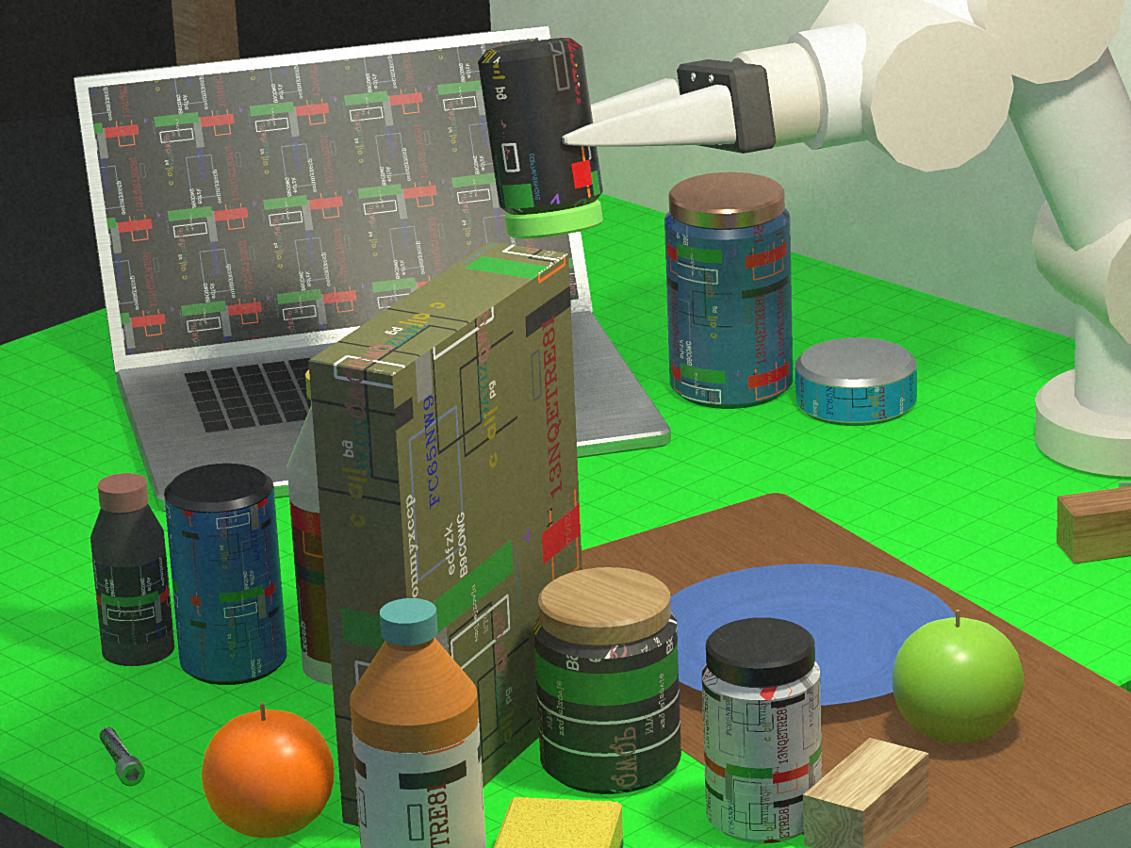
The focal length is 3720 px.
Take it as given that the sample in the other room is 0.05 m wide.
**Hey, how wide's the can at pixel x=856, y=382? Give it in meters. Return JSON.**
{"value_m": 0.08}

